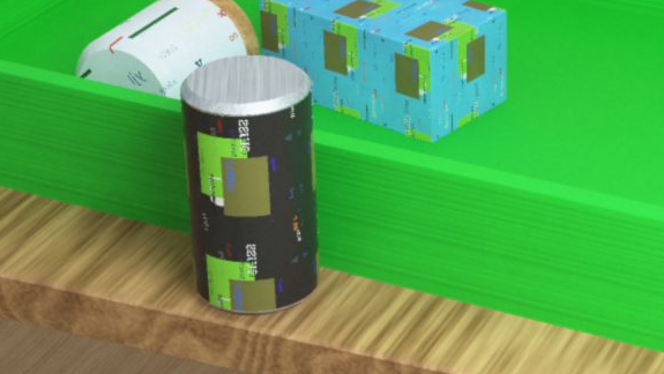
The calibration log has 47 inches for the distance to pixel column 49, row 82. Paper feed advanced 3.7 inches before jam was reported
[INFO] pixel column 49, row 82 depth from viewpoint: 47 inches
